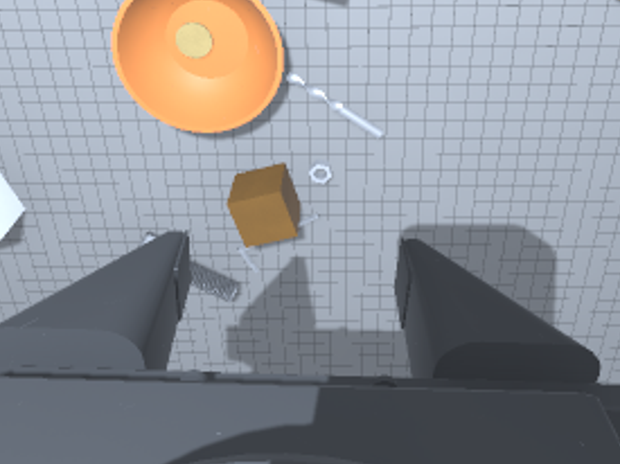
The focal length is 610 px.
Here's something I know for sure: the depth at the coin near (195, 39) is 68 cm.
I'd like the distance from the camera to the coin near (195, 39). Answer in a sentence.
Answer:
Measured from the camera, the coin near (195, 39) is 68 cm away.
